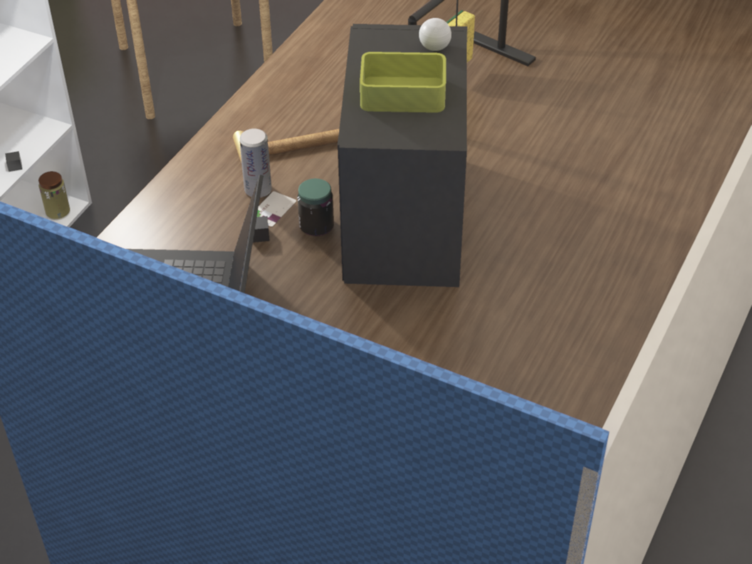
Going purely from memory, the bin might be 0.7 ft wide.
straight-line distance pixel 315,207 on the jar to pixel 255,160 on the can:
0.5 ft
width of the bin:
0.5 ft
